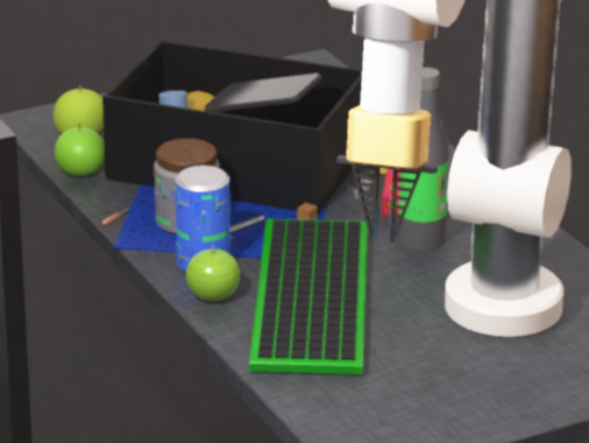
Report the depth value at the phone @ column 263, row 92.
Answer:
roughly 3.17 m
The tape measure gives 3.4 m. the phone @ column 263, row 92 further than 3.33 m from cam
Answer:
yes
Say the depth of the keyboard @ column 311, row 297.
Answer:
roughly 3.1 m
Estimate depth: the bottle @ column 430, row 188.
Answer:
roughly 3.21 m
